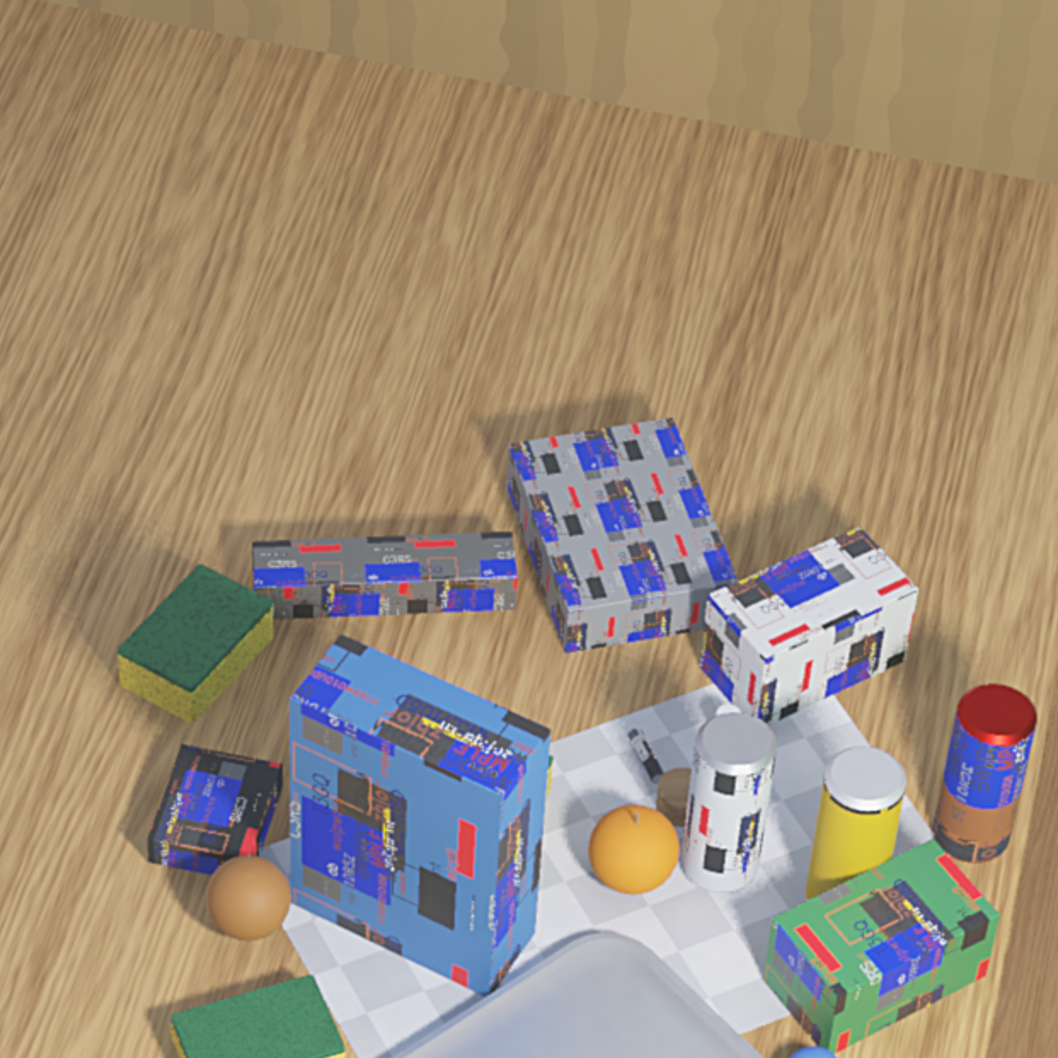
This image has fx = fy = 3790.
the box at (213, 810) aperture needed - 0.08 m.
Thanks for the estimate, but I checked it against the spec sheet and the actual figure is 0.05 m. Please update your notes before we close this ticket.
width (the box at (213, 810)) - 0.05 m.
